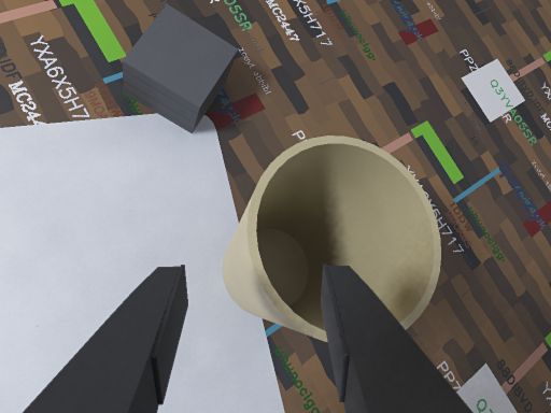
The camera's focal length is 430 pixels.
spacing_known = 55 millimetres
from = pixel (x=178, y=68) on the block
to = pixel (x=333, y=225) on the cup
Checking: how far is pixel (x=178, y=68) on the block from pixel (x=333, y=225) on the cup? 55 millimetres
